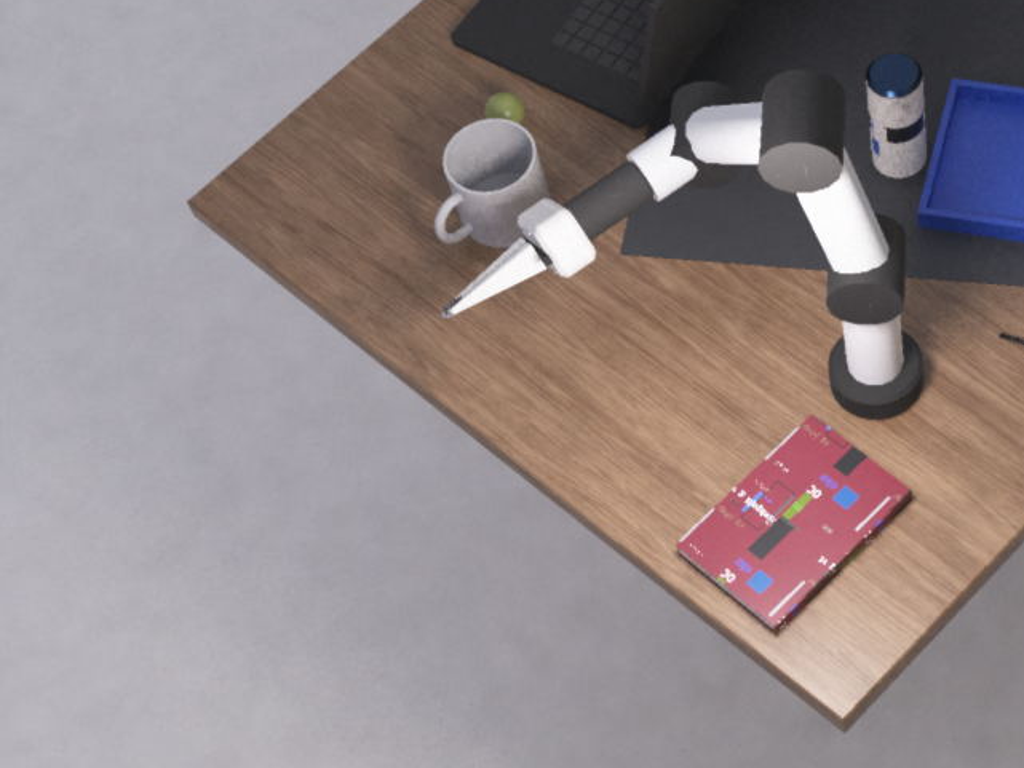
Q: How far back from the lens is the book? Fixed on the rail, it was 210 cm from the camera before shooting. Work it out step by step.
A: Distance ≈ 210.0 cm (as stated)
No estimate is needed, so the answer is 210.0 cm.
